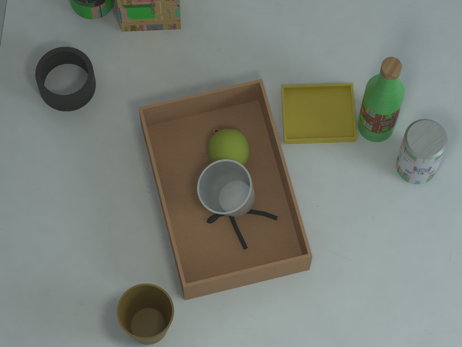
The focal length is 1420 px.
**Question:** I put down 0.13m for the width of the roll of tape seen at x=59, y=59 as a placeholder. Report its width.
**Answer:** about 0.09m

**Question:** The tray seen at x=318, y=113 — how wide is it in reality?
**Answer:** about 0.12m

